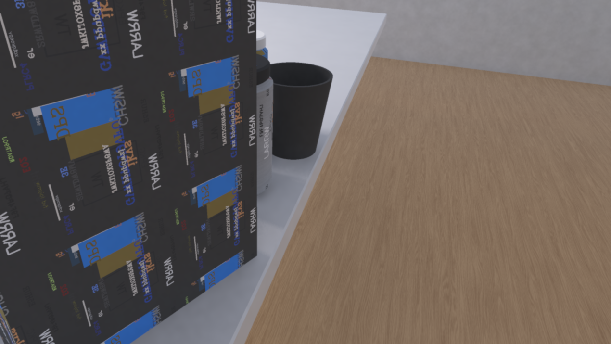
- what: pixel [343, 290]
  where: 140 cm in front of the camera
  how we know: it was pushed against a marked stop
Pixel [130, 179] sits 29.9 cm from the camera.
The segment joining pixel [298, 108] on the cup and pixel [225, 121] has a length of 24.4 cm.
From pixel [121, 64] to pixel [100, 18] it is 2.9 cm.
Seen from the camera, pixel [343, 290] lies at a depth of 140 cm.
